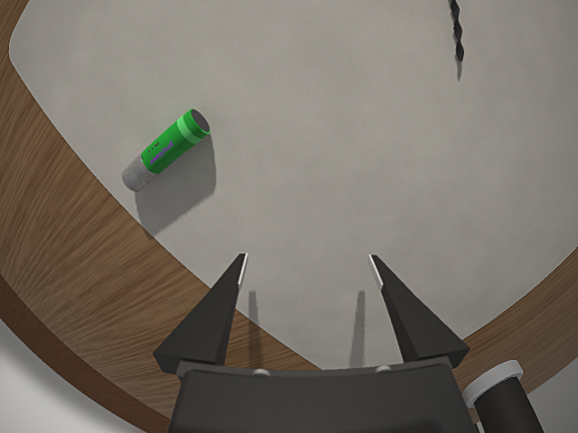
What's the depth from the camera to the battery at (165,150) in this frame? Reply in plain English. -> Looks like 10.9 centimeters.
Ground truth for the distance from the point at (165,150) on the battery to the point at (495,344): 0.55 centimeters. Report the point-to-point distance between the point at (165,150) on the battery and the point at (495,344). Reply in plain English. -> That 0.55 centimeters doesn't fit this picture. I'd estimate 33 centimeters.
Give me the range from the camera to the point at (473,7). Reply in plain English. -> About 8.5 centimeters.
